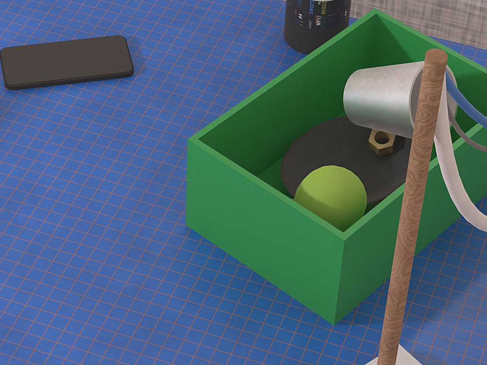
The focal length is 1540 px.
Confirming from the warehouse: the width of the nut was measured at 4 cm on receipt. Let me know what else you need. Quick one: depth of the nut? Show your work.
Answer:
Actual size: about 4.0 cm (as stated)
Edges: (368, 140), (393, 146)
Size in the image = sqrt((393 - 368)^2 + (146 - 140)^2) = 26 px
Distance from the camera = focal length * actual size / size in the image = 1540 * 4.0 / 26 = 236.9 cm
